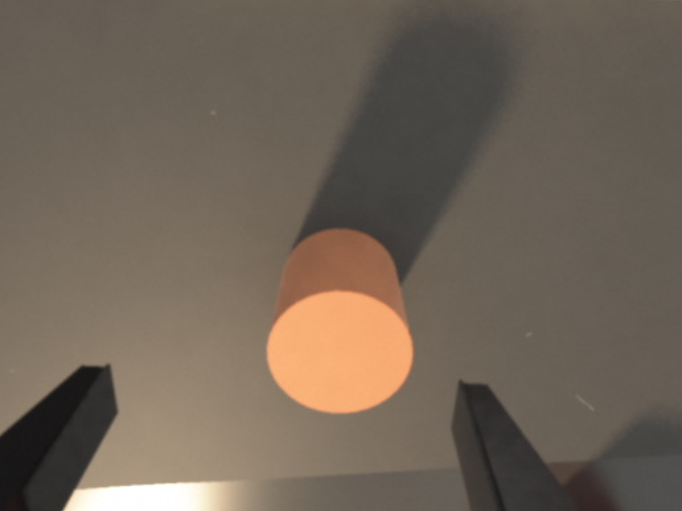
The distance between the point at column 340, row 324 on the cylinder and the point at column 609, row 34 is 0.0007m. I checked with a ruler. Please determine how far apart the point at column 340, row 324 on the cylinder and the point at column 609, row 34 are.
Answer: About 0.114m, going by the photo. Is 0.0007m a typo?
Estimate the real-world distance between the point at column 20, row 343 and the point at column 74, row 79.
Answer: 0.103m
